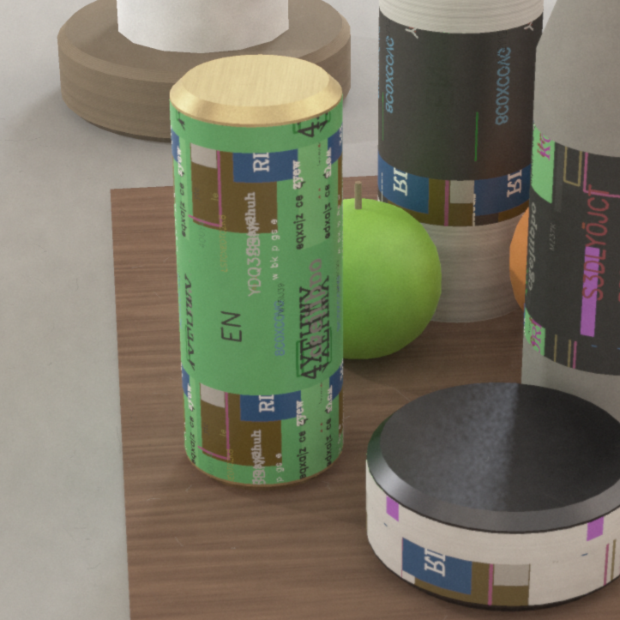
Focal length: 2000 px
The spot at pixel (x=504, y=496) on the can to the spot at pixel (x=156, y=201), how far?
roughly 12.6 inches
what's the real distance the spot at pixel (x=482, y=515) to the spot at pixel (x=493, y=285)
roughly 7.5 inches
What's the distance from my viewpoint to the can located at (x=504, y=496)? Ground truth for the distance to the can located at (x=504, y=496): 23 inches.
23 inches
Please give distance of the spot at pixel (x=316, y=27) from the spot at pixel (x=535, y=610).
roughly 17.1 inches
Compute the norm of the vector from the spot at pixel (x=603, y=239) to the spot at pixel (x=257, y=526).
roughly 5.6 inches
